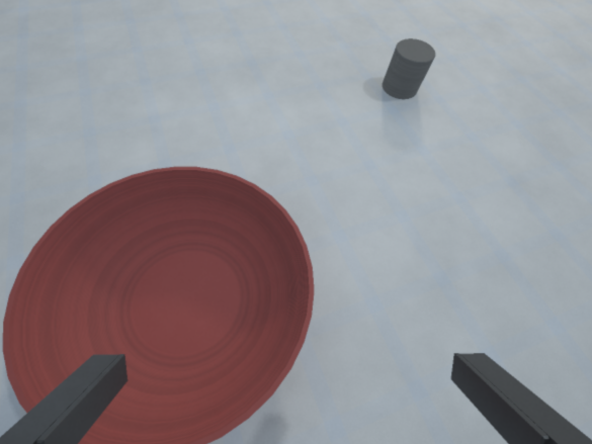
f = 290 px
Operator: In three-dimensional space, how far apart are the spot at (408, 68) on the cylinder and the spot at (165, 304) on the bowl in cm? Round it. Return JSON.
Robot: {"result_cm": 31}
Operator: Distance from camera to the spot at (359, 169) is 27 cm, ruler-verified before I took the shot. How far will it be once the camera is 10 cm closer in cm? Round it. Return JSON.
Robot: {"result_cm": 17}
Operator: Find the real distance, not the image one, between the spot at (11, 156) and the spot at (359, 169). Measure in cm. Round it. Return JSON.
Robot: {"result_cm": 31}
